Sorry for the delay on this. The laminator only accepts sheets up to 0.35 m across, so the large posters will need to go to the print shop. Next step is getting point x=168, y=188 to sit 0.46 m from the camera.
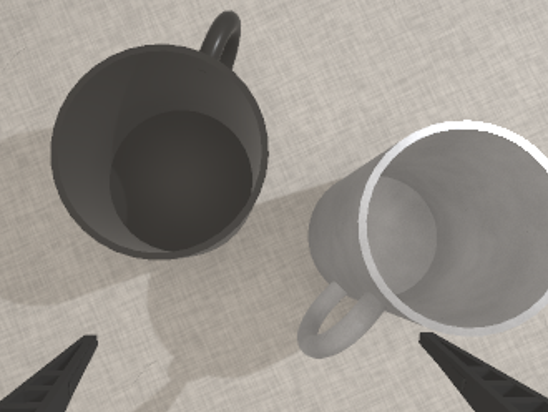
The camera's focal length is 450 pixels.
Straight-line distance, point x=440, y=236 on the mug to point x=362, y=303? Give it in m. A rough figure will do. 0.11 m
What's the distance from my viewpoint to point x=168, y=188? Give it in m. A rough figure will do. 0.26 m
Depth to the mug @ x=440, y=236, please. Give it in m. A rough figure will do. 0.27 m
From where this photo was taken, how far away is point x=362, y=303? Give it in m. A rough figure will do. 0.18 m
